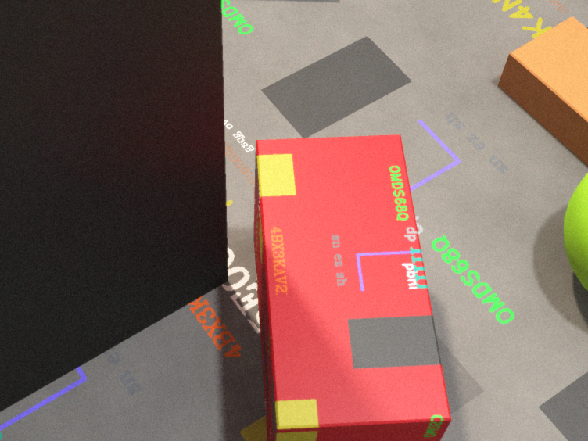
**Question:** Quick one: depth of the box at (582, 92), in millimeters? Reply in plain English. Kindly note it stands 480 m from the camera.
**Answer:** That 480 m doesn't fit this picture. I'd estimate 481 mm.

